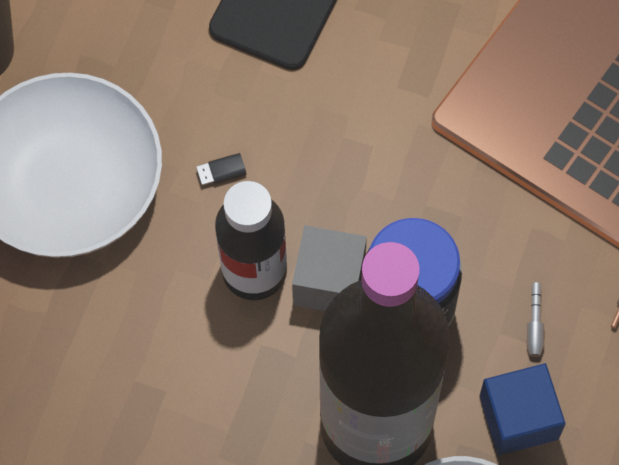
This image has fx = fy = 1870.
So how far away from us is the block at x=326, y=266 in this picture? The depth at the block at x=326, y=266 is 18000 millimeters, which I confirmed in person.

Roughly 1255 millimeters. The 18000 millimeters figure must have the wrong number or unit.

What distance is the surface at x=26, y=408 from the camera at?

1266 millimeters

